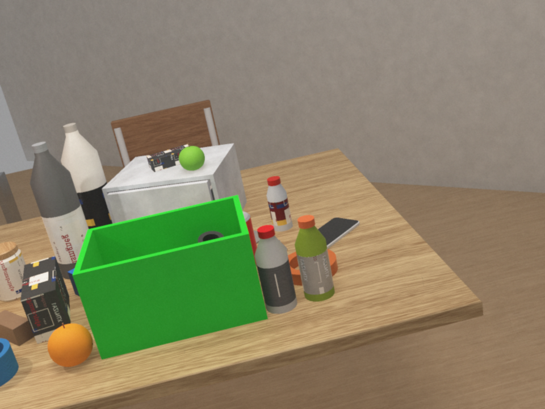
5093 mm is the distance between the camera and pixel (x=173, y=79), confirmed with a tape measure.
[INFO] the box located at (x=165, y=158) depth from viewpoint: 1776 mm
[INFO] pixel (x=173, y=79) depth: 5093 mm
